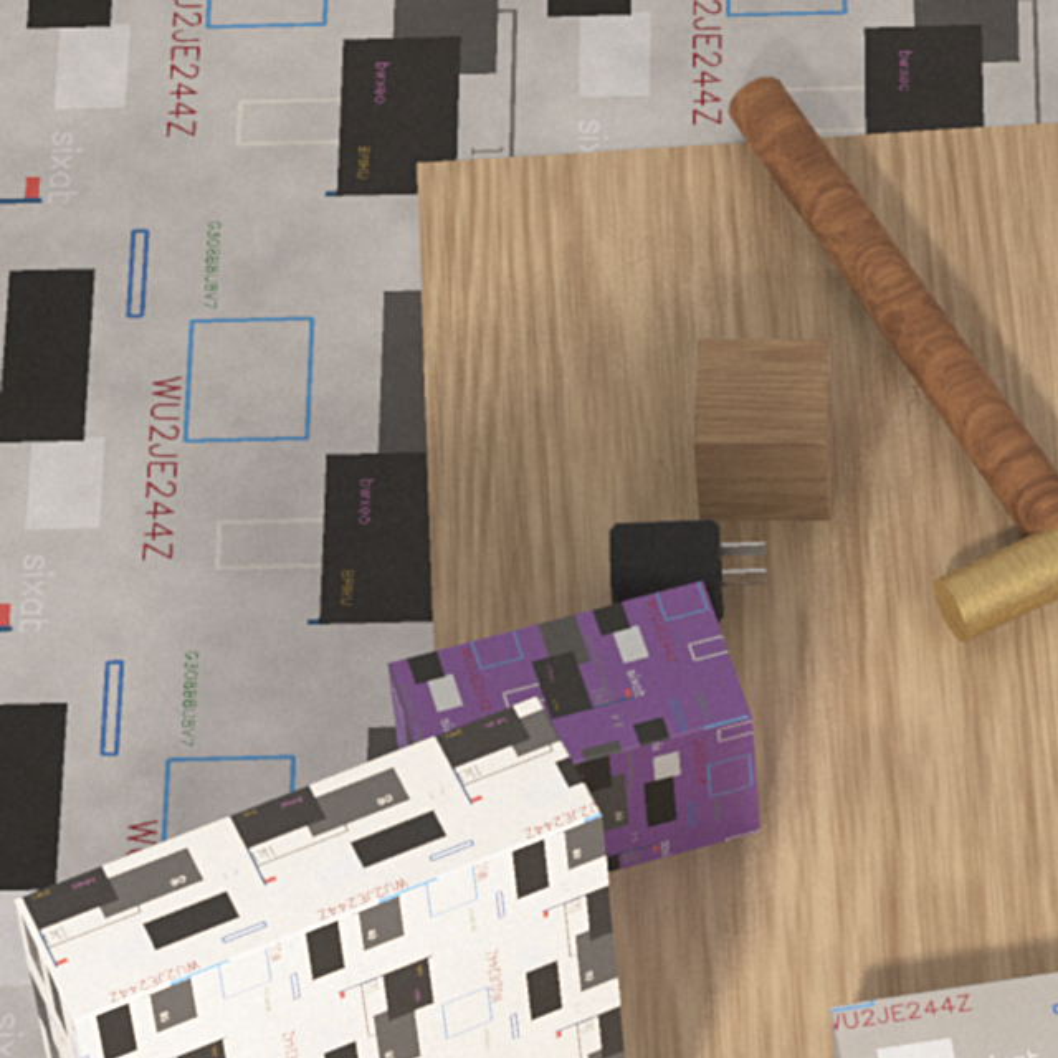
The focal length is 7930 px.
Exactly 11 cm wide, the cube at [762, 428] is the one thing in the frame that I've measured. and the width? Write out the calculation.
Actual span = 11.0 cm (as stated)
There's nothing to calculate: the width is 11.0 cm.
